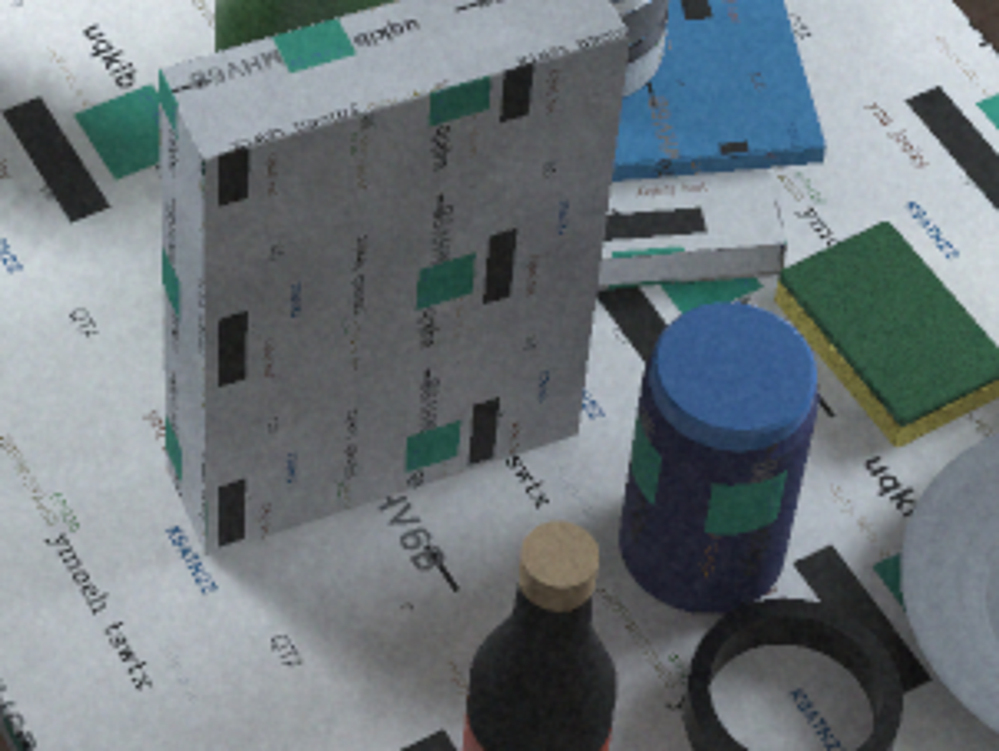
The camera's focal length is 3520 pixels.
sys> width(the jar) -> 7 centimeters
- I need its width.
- 7 centimeters
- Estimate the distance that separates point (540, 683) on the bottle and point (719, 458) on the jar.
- 16 centimeters
